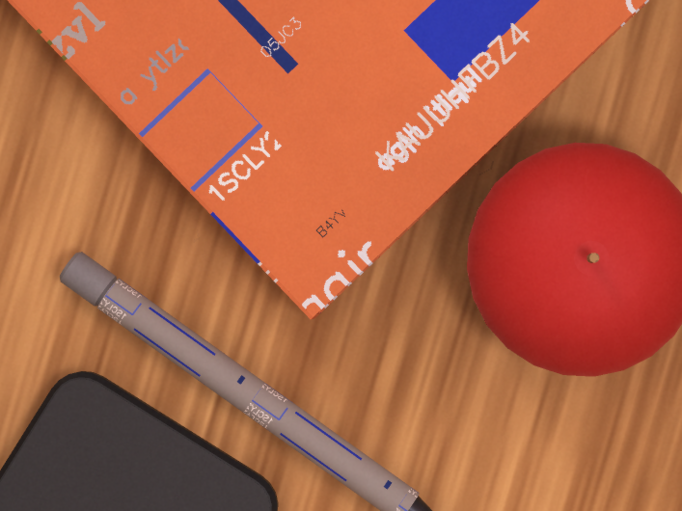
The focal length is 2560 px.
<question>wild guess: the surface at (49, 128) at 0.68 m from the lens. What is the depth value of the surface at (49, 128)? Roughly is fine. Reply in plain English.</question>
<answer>Roughly 0.73 m.</answer>
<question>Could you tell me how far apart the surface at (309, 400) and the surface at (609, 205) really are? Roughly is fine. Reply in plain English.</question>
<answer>Around 0.11 m.</answer>
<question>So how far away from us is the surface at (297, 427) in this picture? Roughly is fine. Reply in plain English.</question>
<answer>That's 0.71 m.</answer>
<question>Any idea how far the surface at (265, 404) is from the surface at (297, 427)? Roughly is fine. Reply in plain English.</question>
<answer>Around 0.01 m.</answer>
